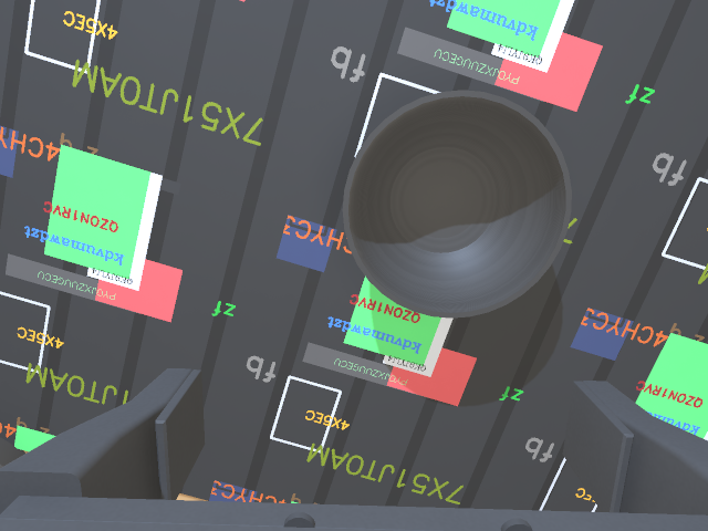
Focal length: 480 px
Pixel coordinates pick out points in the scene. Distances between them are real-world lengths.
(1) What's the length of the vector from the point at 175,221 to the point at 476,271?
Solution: The distance is about 7.5 inches.
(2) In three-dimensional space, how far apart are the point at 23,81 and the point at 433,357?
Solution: Roughly 12.1 inches in a straight line.
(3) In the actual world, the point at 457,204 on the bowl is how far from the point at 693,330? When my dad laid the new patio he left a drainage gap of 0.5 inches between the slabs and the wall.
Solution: I get 7.1 inches.
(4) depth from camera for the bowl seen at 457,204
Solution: Somewhere near 11.6 inches.
